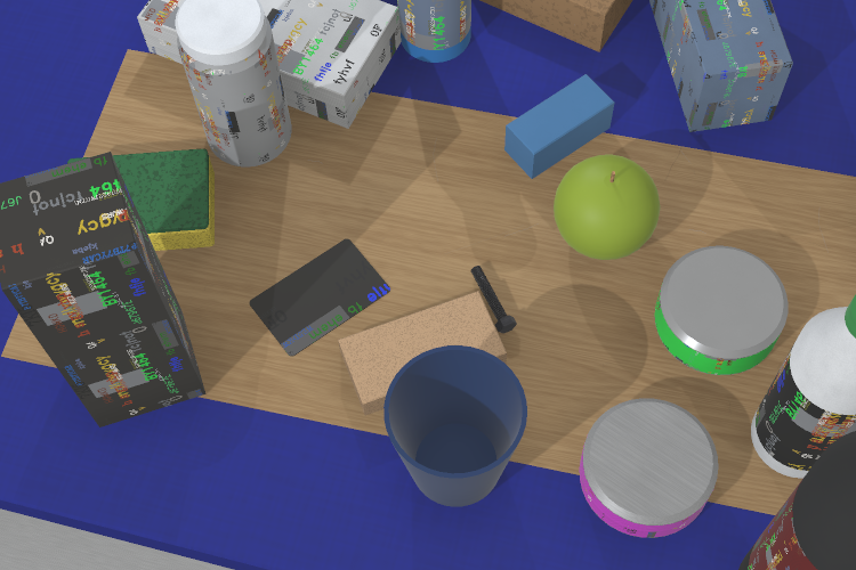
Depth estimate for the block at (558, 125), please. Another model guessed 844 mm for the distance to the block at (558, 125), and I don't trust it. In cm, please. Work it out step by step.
Actual span ~ 4.1 cm
Edge pixels: (543, 102), (574, 150)
Span in the image = sqrt((574 - 543)**2 + (150 - 102)**2) = 57 px
Focal length ~ 1250 px
Depth = focal length * actual span / span in the image = 1250 * 4.1 / 57 = 89.9 cm
